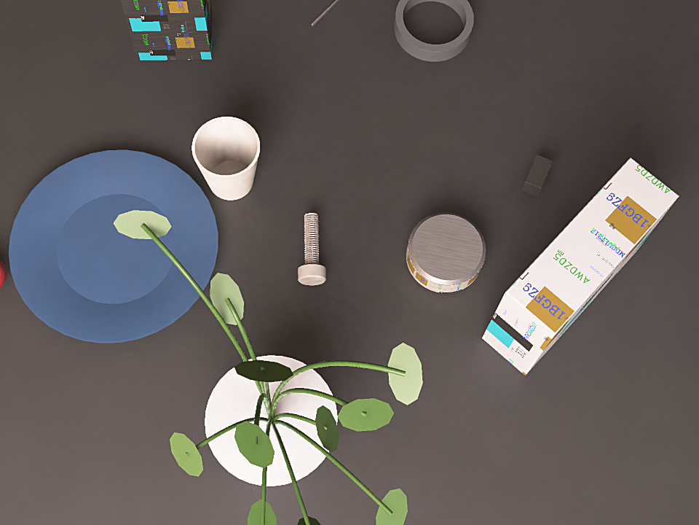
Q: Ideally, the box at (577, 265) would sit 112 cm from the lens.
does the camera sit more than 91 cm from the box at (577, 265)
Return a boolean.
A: True
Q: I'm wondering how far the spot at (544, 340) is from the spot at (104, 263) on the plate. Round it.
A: About 48 cm.
